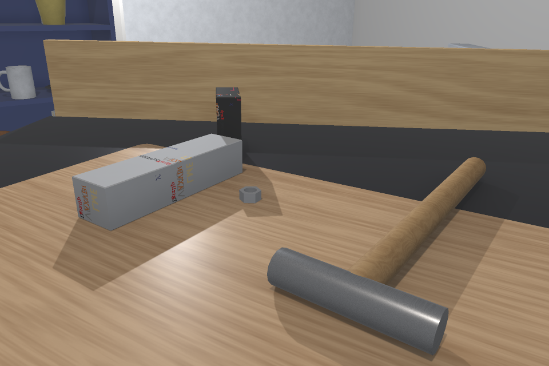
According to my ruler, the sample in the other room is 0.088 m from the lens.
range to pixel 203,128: 0.705 m
